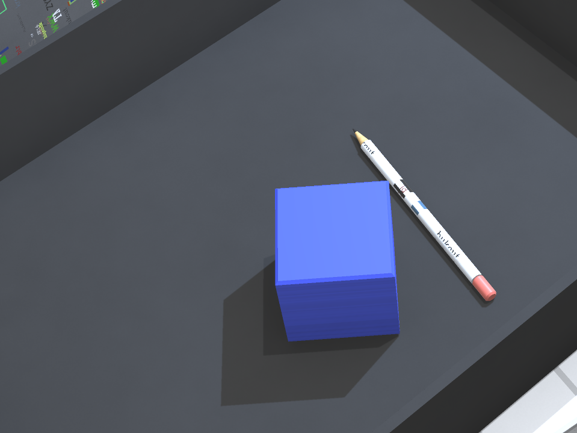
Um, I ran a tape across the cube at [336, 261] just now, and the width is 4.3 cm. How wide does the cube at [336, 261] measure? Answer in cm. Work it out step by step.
Actual span ≈ 4.3 cm (your figure)
No estimate is needed, so the answer is 4.3 cm.
